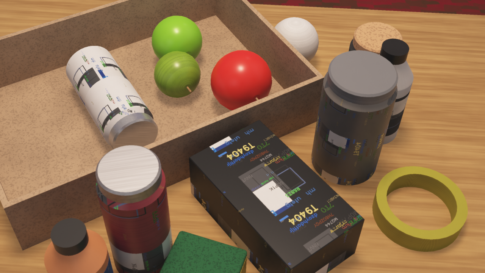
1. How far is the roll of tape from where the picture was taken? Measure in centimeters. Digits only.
64.2
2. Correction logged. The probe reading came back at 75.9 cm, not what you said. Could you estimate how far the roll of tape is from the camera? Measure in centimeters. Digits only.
75.9
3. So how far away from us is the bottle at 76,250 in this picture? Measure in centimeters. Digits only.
61.8
